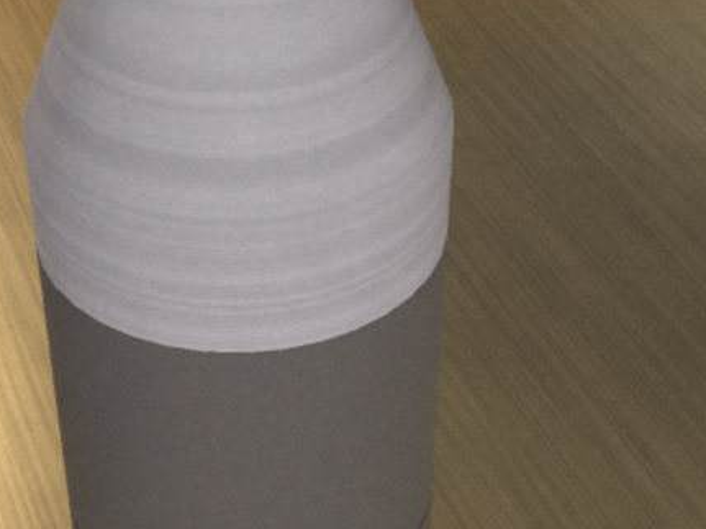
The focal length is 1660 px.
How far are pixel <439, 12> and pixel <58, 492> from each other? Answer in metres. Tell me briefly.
About 0.194 m apart.
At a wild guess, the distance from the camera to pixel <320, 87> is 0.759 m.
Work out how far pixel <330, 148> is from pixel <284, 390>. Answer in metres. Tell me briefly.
~0.031 m
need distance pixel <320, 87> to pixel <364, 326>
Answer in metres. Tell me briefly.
Looks like 0.031 m.
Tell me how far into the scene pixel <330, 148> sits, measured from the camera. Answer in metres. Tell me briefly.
0.178 m, roughly.
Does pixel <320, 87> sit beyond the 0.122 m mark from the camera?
yes
